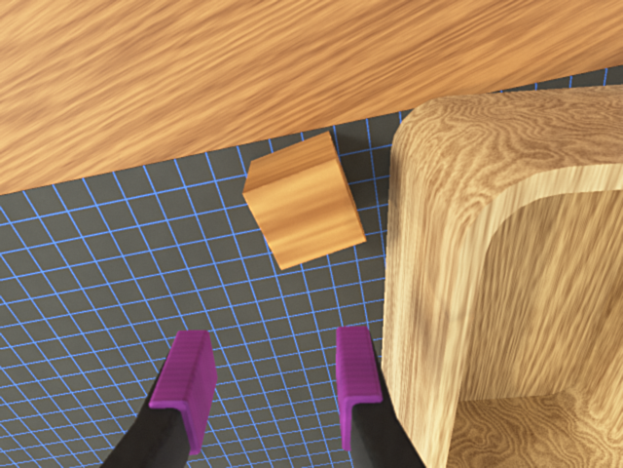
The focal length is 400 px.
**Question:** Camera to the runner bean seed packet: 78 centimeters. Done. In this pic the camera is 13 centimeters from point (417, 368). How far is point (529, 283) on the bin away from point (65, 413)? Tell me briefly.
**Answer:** The segment joining point (529, 283) on the bin and point (65, 413) has a length of 24 centimeters.

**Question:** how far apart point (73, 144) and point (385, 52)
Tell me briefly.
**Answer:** The 3D distance between point (73, 144) and point (385, 52) comes to 11 centimeters.

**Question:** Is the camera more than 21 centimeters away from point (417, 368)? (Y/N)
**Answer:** N.

